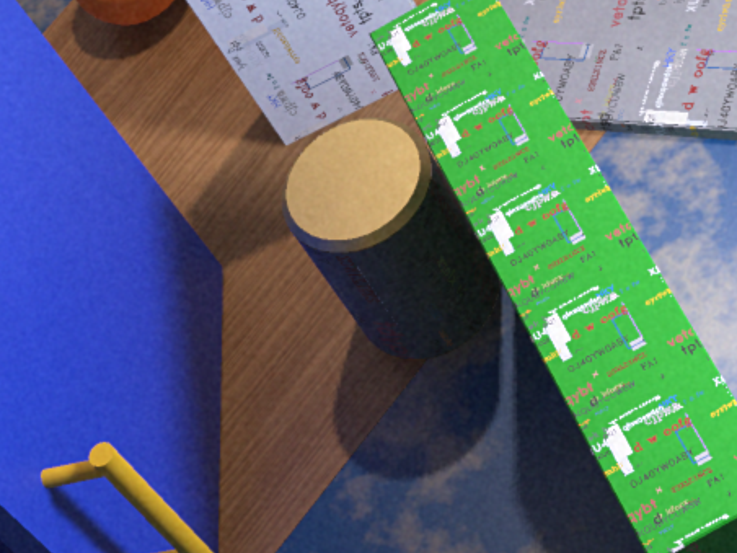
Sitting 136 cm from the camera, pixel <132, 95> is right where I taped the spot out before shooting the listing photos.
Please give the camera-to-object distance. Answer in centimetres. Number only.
136

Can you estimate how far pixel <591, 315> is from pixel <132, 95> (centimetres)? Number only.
49

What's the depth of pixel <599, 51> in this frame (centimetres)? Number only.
125

